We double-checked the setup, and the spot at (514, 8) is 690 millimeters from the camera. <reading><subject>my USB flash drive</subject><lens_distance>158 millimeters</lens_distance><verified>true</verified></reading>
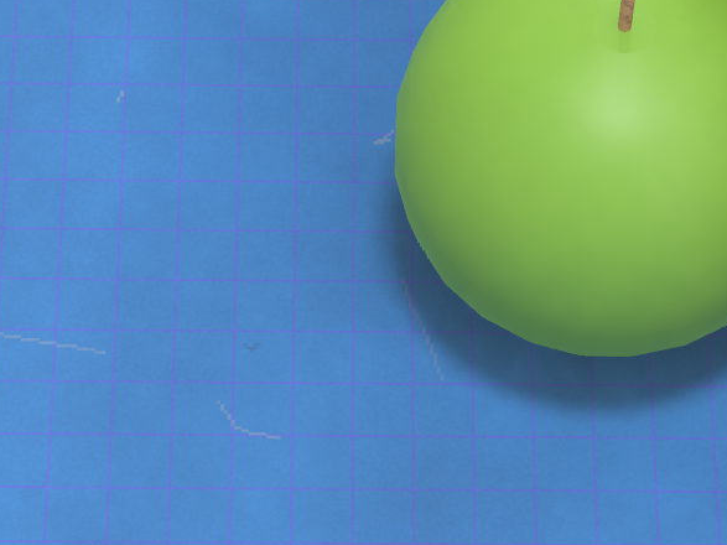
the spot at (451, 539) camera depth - 714 millimeters
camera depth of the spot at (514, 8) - 690 millimeters
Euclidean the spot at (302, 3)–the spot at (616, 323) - 124 millimeters
